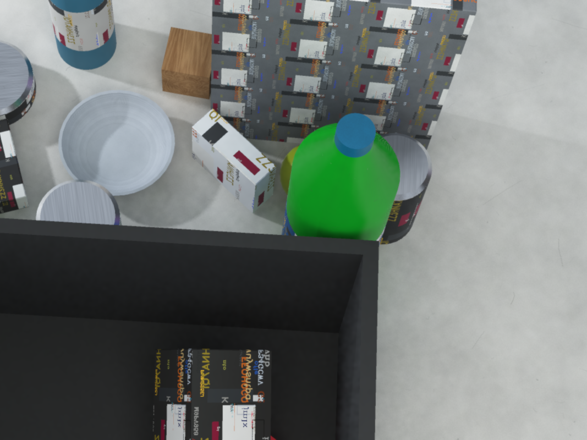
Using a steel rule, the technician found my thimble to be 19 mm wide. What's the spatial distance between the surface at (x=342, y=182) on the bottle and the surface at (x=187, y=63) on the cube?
About 333 mm apart.
